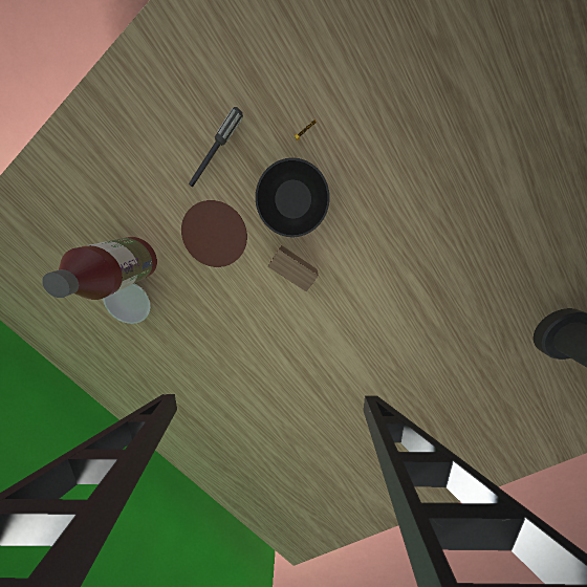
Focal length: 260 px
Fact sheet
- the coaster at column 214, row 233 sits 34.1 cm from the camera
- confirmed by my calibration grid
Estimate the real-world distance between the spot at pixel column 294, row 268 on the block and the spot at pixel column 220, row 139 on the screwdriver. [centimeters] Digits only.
17.1
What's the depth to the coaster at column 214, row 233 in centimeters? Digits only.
34.1
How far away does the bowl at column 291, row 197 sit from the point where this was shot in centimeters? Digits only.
32.3
